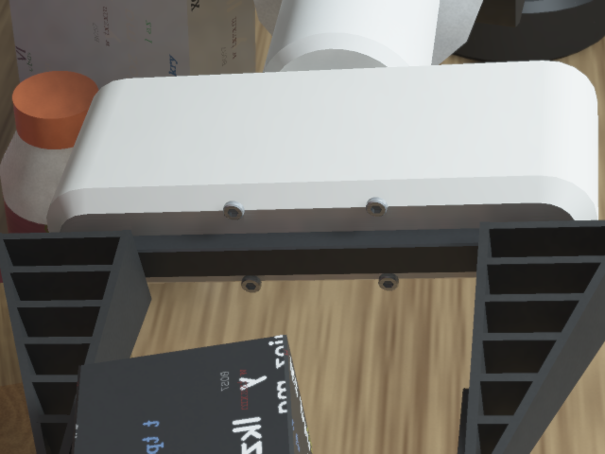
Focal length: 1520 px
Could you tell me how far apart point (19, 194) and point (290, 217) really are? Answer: ~8.1 in
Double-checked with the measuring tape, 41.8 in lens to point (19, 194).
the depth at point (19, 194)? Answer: 41.8 in
